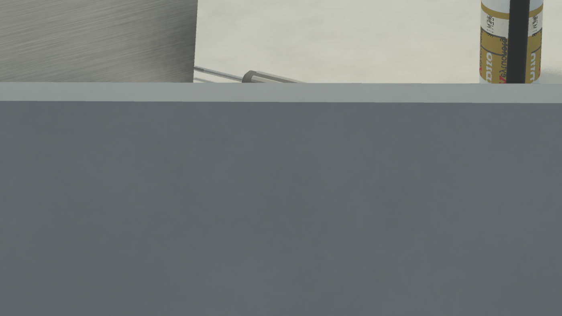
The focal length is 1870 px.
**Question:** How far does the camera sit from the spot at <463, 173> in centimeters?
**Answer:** 93.9 cm

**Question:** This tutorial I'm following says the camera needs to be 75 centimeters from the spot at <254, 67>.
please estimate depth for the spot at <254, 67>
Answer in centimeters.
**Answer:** 158.4 cm

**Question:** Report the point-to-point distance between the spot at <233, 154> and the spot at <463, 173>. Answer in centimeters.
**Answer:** 11.6 cm

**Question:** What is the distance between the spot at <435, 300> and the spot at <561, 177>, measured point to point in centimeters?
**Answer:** 9.9 cm

